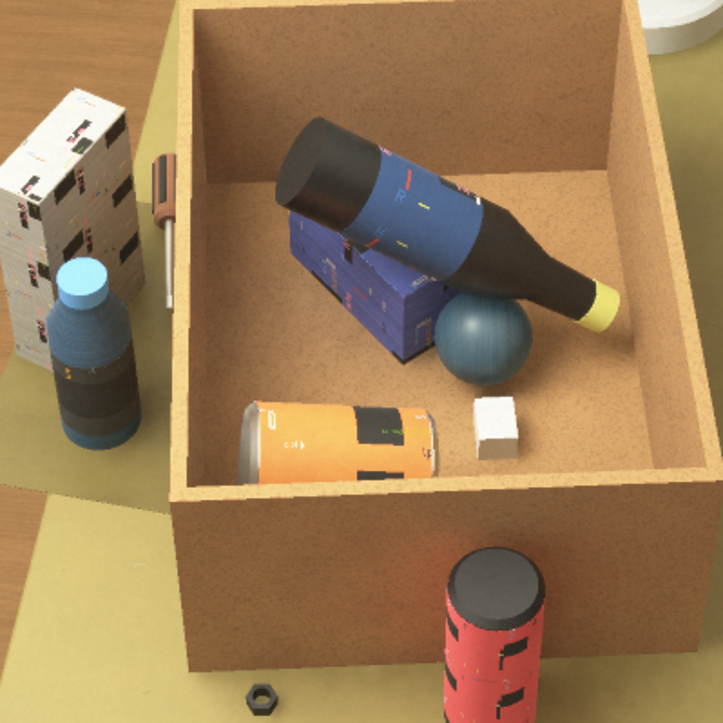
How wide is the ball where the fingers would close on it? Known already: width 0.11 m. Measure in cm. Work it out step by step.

True span = 11.0 cm (from the question)
No estimate is needed, so the answer is 11.0 cm.
